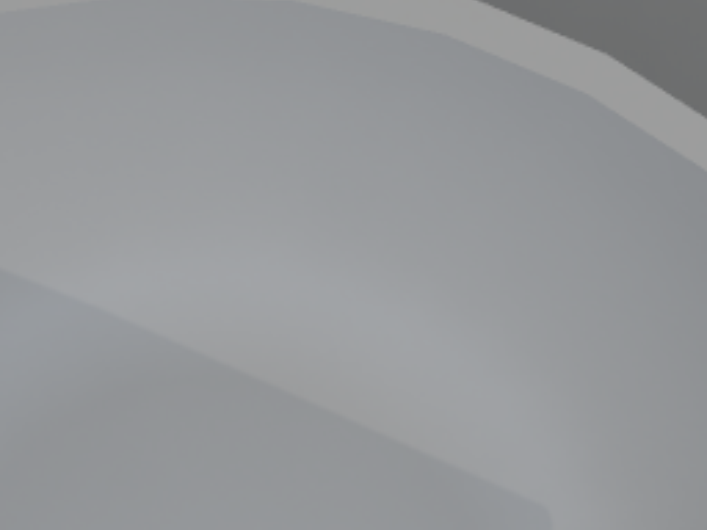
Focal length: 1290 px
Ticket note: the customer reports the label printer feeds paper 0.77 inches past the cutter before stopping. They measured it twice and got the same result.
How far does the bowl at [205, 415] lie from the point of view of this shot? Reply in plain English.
It's roughly 4.7 inches from the lens.

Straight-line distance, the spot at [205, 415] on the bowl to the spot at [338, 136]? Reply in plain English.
About 1.2 inches apart.

